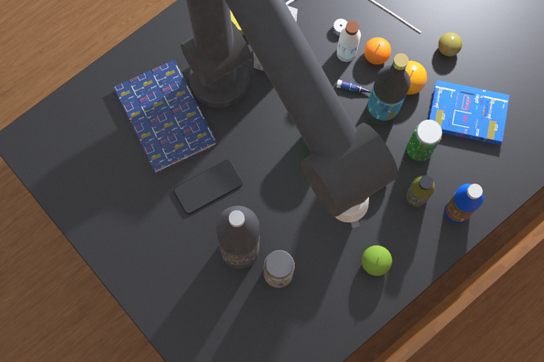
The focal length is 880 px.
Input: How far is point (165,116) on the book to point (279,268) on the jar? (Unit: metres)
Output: Around 0.47 m.
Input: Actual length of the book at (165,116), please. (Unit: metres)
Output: It's 0.23 m long.
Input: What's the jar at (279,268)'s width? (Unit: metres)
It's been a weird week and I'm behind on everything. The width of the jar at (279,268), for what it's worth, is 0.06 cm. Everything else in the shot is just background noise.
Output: That 0.06 cm doesn't fit this picture. I'd estimate 0.06 m.
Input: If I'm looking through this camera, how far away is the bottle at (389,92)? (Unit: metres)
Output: 1.9 m, roughly.
